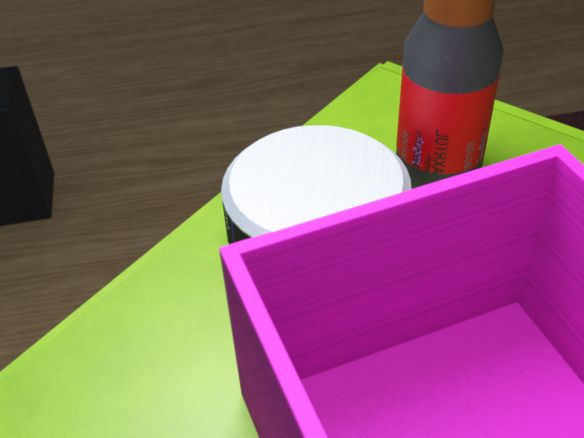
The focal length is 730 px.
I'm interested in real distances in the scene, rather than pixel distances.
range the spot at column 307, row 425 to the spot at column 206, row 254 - 16.8cm.
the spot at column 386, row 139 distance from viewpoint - 39.9cm.
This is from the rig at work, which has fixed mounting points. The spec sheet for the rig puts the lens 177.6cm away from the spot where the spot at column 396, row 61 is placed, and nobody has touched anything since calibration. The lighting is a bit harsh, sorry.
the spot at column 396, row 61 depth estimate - 177.6cm.
